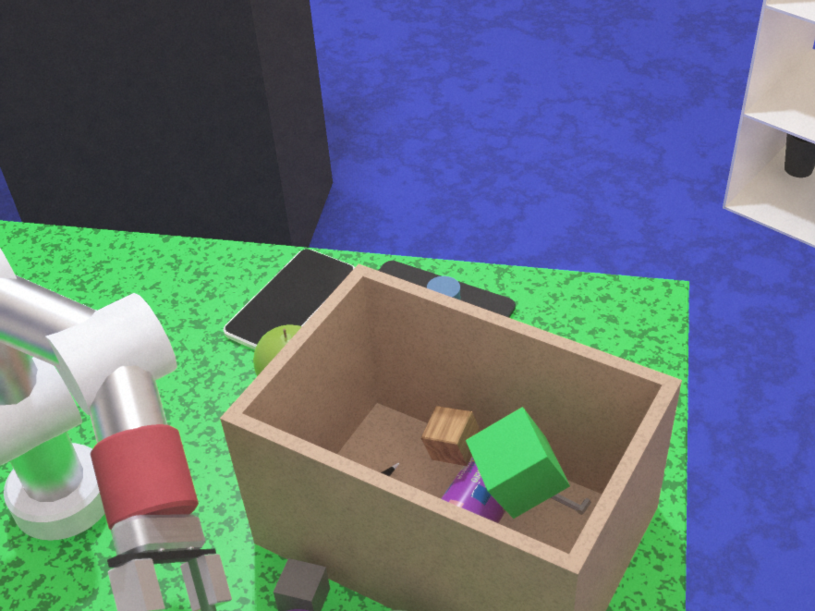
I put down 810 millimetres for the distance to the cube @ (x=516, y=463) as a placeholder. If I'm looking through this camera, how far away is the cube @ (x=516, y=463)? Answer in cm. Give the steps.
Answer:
Actual span ≈ 6.1 cm
Opposite edges: (483, 482), (549, 444)
Apparent span = √((549 - 483)² + (482 - 444)²) = 76 px
Focal length ≈ 1090 px
Depth = focal length × actual span / apparent span = 1090 × 6.1 / 76 = 87.5 cm
